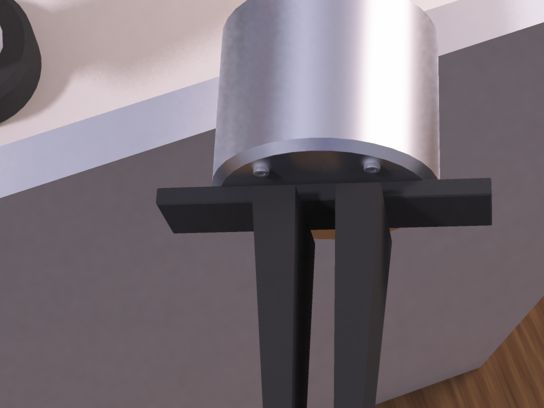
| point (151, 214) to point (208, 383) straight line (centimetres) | 42.1 |
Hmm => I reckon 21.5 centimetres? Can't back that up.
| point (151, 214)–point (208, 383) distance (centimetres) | 42.1 |
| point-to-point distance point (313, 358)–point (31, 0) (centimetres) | 41.4 |
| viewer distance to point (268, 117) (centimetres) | 38.2 |
